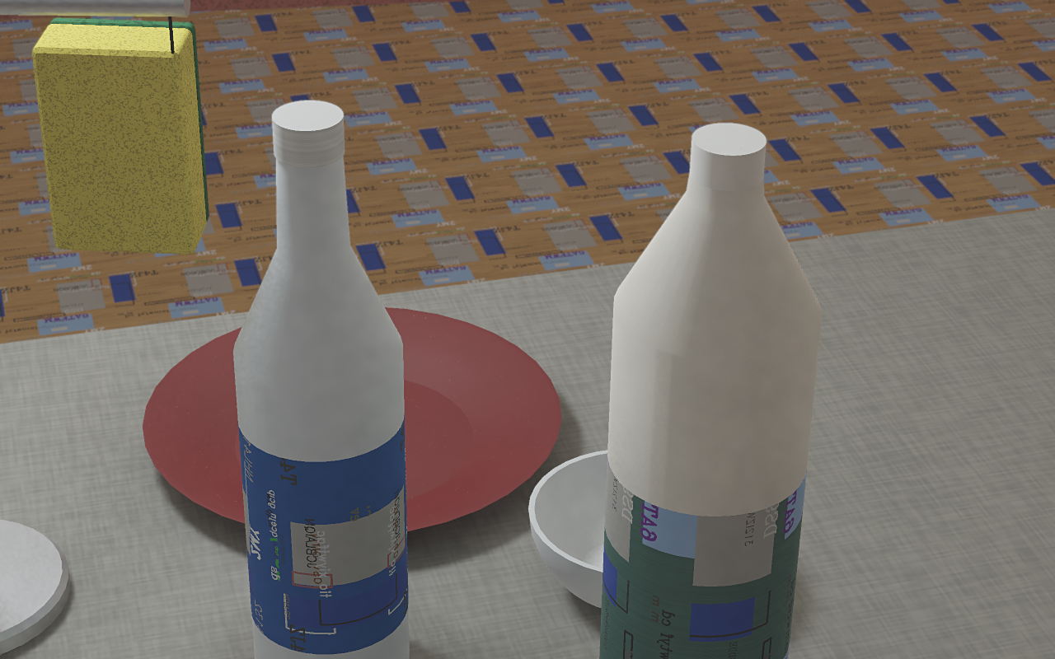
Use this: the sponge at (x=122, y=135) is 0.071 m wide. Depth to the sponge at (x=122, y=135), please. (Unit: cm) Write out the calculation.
Physical size = 7.1 cm (from the question)
Endpoints: (42, 142), (202, 130)
Size in the image = √((202 − 42)² + (142 − 130)²) = 160 px
Focal length ≈ 2090 px
Depth = focal length × physical size / size in the image = 2090 × 7.1 / 160 = 92.7 cm
